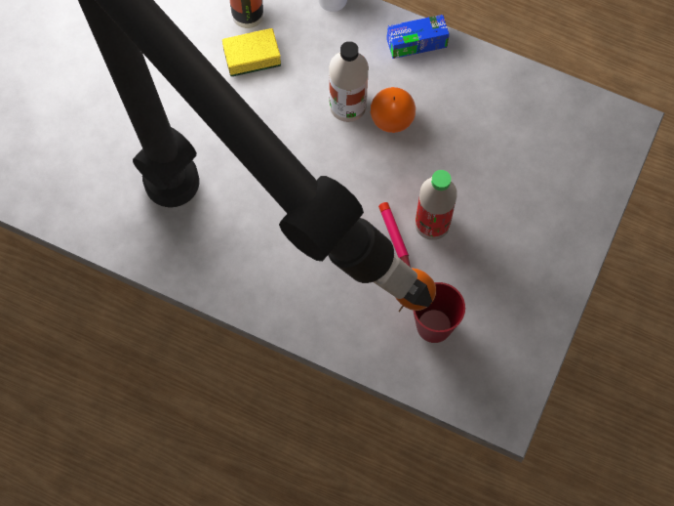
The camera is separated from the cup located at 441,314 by 1.95 m.
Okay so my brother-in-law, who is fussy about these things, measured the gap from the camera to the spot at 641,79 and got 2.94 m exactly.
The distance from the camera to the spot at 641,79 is 2.94 m.
